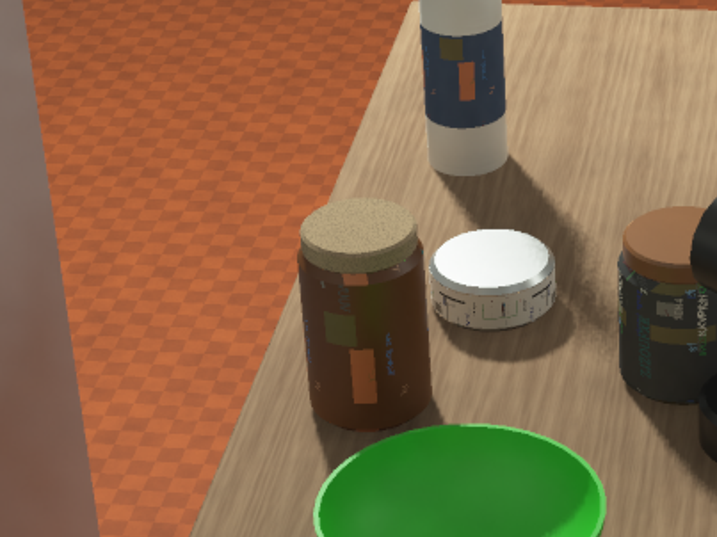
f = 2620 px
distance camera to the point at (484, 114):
1.9m.
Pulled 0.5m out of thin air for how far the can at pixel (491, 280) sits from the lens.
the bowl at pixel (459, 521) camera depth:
1.6m.
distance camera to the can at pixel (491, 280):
1.7m.
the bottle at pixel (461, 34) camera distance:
1.9m.
